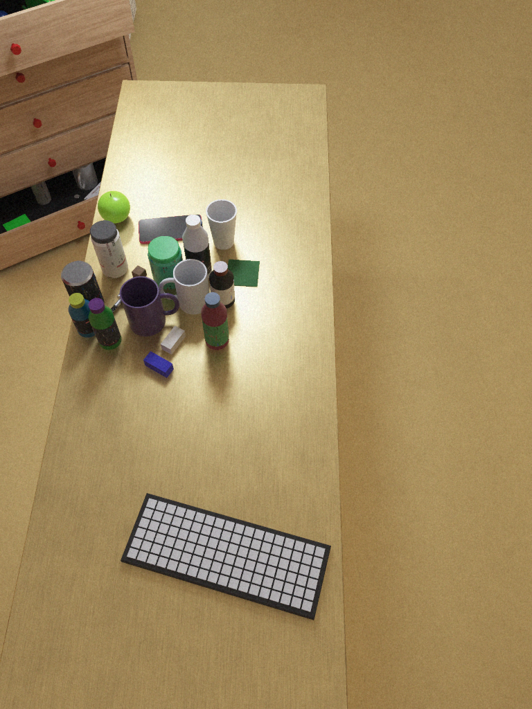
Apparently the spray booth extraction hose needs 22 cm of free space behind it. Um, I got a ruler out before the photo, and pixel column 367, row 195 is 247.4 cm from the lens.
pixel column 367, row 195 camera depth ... 247.4 cm
